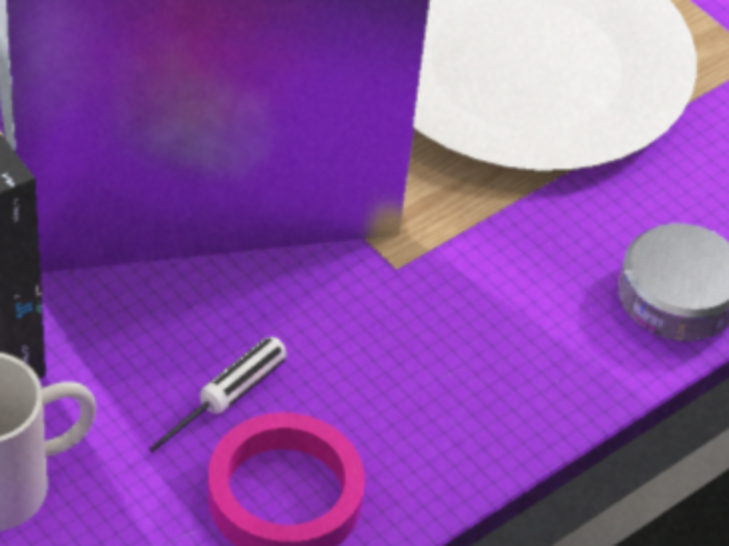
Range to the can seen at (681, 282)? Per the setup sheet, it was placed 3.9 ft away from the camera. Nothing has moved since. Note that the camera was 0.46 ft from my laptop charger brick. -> 3.9 ft
